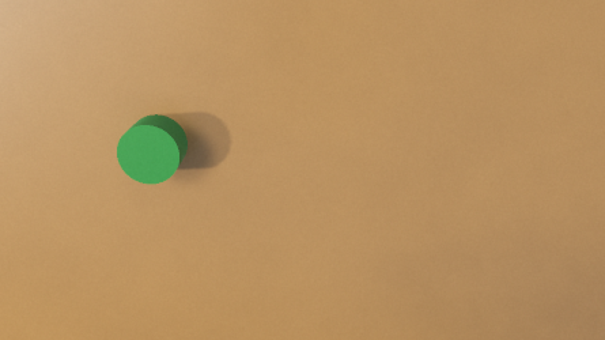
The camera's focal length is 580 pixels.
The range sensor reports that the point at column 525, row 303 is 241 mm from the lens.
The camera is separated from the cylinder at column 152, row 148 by 203 mm.
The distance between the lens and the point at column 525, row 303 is 241 mm.
